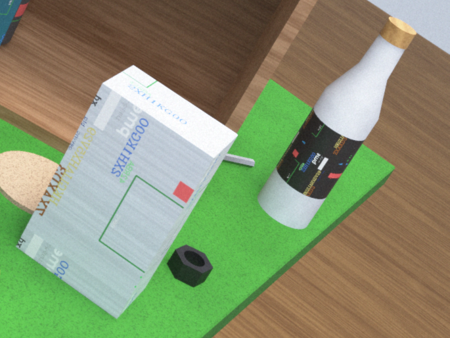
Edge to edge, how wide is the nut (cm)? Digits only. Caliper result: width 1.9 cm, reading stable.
1.9
